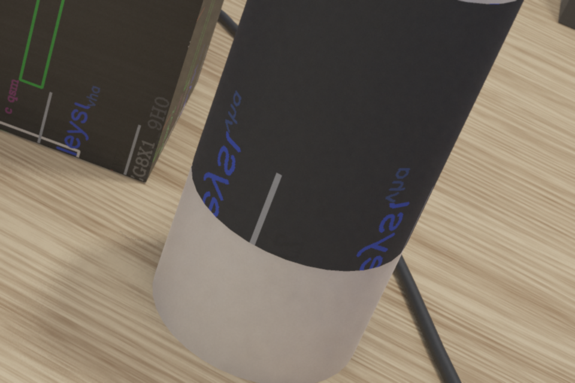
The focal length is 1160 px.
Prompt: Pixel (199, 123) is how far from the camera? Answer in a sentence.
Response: The distance from the camera to pixel (199, 123) is 39.6 centimetres.

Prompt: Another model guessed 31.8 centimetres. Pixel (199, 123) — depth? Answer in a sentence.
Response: The distance between the lens and pixel (199, 123) is 39.6 centimetres.

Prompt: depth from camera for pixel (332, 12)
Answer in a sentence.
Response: The camera depth at pixel (332, 12) is 24.6 centimetres.

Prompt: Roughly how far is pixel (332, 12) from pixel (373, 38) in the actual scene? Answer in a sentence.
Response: The distance from pixel (332, 12) to pixel (373, 38) is 1 centimetre.

